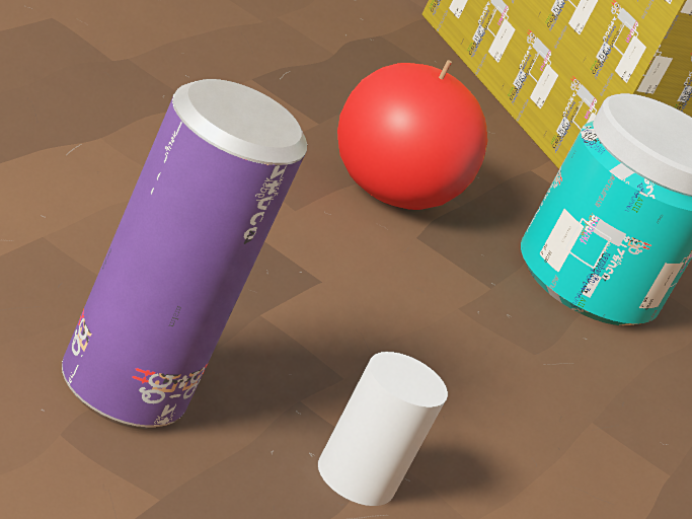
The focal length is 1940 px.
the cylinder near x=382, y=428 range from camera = 76.3 centimeters.
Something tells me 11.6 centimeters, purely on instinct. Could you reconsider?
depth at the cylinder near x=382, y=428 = 76.3 centimeters.
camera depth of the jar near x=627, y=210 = 96.6 centimeters.
